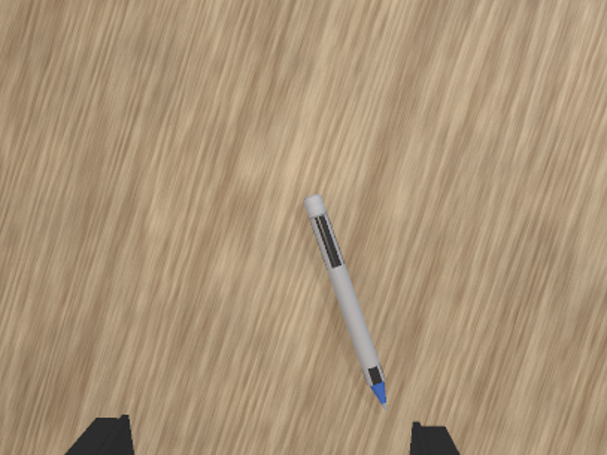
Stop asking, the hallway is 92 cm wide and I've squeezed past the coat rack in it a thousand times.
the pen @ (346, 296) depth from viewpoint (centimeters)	20.9
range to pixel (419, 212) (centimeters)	21.7
